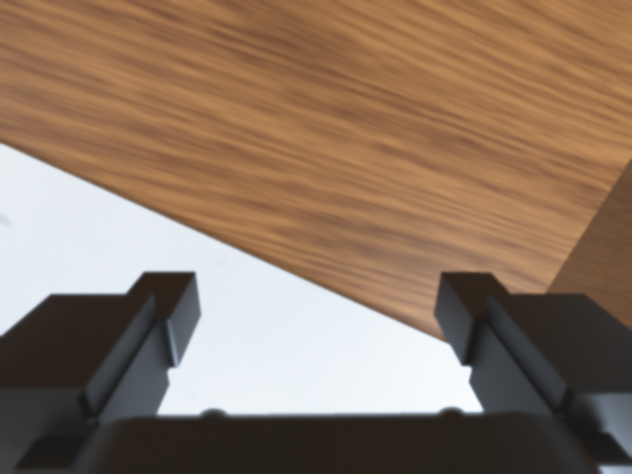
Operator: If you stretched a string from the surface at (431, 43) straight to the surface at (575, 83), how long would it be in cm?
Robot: It's about 5.5 centimetres.
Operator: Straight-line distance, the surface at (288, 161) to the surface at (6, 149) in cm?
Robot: They're about 9.6 centimetres apart.
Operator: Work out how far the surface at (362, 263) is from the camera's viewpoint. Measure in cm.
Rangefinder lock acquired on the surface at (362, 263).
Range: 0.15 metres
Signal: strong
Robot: It's 15 centimetres.
